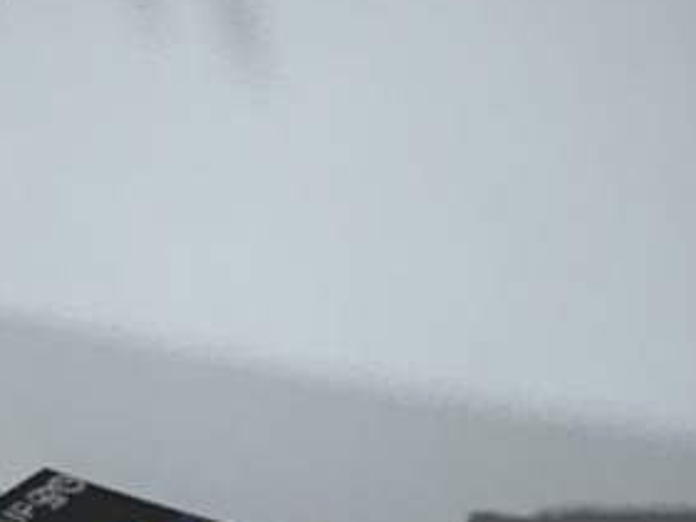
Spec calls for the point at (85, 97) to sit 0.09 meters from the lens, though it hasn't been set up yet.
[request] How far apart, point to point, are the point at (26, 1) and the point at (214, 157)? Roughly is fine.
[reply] 0.08 meters
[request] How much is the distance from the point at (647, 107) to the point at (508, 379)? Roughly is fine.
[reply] 0.07 meters
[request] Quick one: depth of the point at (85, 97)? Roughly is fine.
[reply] 0.19 meters
